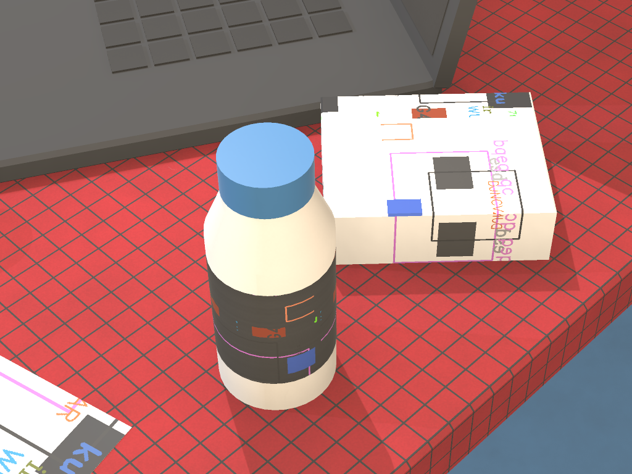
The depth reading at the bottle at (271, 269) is 0.385 meters.
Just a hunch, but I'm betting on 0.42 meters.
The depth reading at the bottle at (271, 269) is 0.385 meters.
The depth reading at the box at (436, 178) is 0.478 meters.
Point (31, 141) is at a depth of 0.52 meters.
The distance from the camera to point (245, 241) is 0.382 meters.
